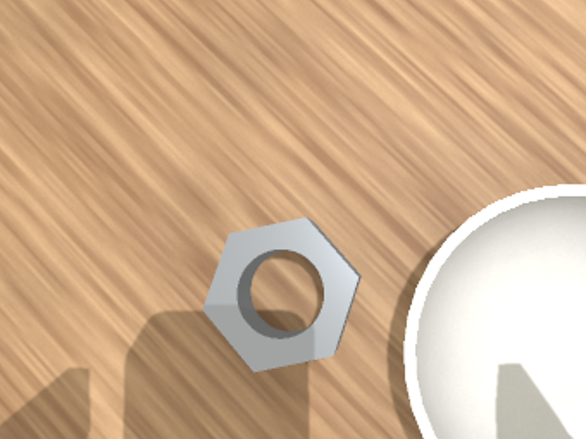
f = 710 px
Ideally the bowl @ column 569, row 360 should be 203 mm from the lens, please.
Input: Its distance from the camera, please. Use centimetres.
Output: 20.6cm
